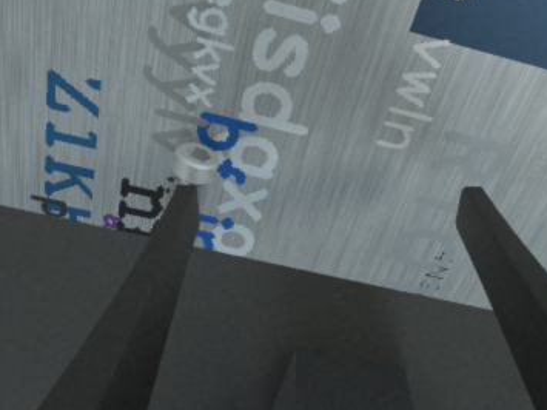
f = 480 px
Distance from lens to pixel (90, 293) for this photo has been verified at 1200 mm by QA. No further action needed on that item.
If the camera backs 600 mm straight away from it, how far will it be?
1800 mm
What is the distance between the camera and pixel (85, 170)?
157 mm
